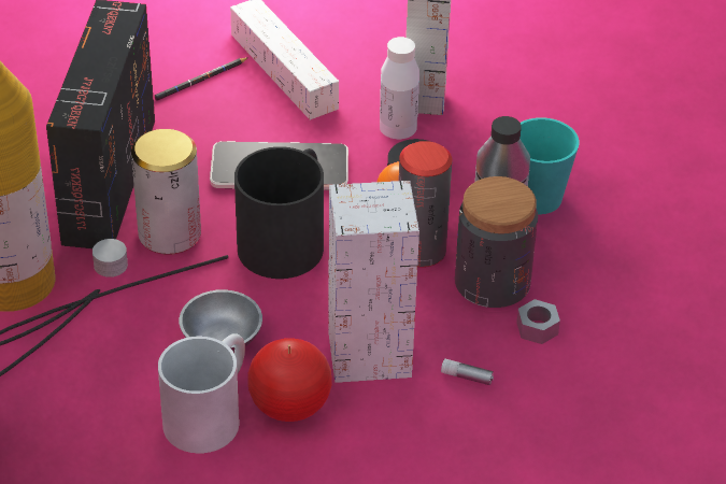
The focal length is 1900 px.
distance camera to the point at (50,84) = 2.2 meters
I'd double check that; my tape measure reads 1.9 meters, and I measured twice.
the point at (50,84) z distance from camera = 1.9 meters
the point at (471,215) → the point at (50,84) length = 0.5 meters
